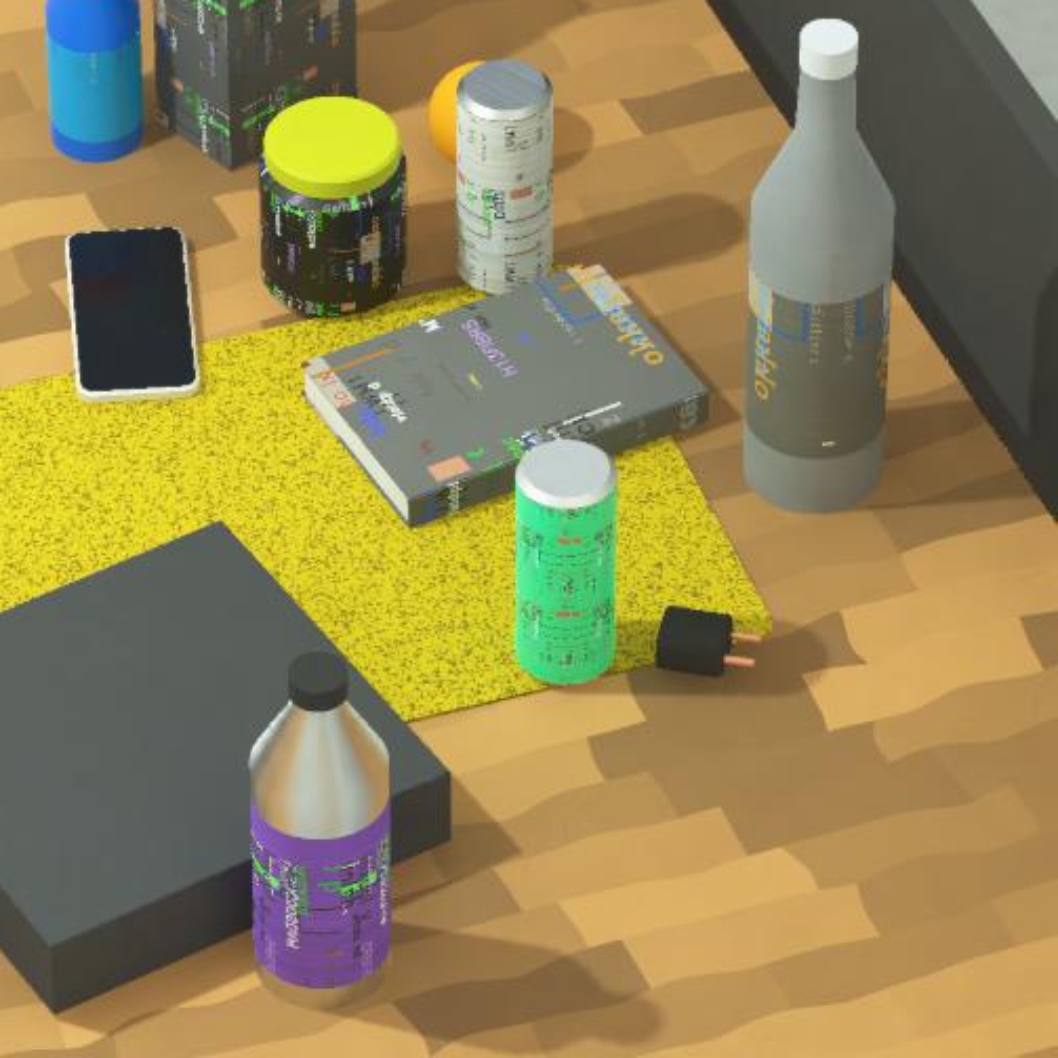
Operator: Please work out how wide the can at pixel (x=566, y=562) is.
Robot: 5 cm
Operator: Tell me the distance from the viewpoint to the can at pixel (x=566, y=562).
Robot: 412 cm
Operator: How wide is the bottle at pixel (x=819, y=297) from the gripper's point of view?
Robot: 7 cm
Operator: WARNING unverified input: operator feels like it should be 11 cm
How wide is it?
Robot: 7 cm
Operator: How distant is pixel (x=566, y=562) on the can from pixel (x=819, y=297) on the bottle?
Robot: 20 cm
